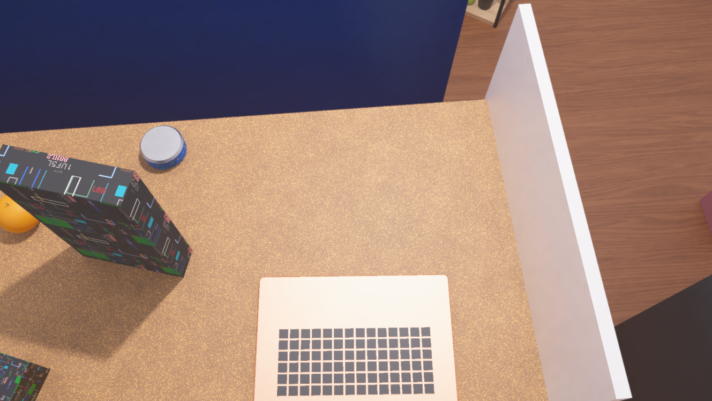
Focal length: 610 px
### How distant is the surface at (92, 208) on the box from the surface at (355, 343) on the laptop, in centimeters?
48 cm

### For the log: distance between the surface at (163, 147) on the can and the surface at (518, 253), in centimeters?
71 cm

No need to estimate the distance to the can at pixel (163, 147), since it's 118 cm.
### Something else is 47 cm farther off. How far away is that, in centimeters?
165 cm

